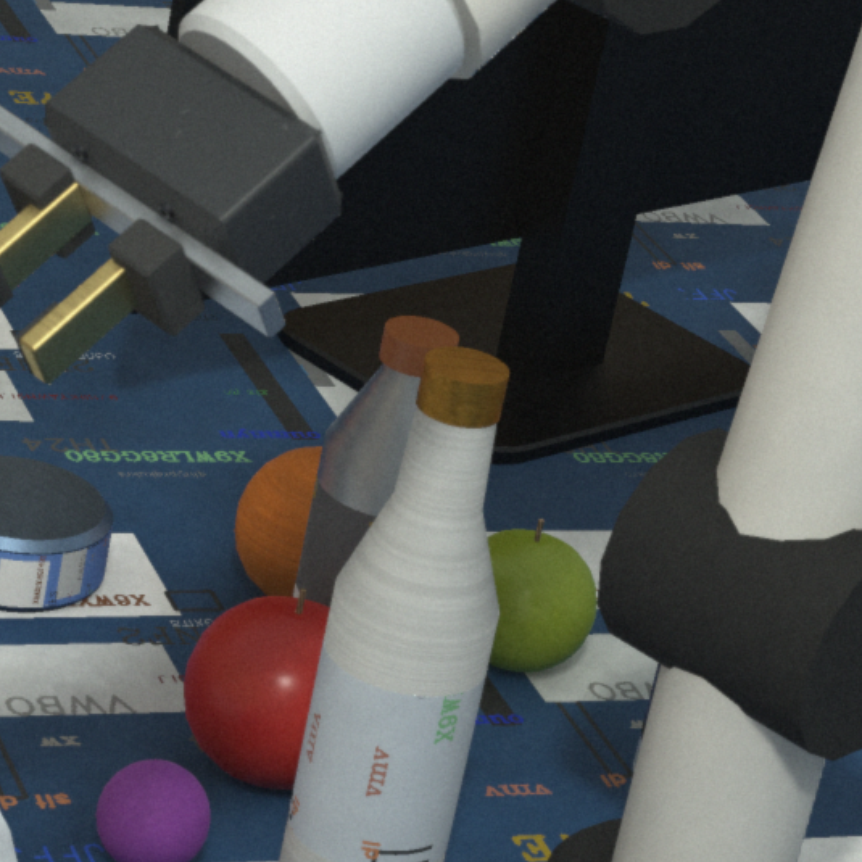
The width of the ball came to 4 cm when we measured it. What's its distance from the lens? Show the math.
True size: about 4.0 cm (as stated)
Edge pixels: (113, 857), (194, 776)
Size in pixels = sqrt((194 - 113)^2 + (857 - 776)^2) = 115 px
Focal length: about 3500 px
Depth = focal length * true size / size in pixels = 3500 * 4.0 / 115 = 121.7 cm
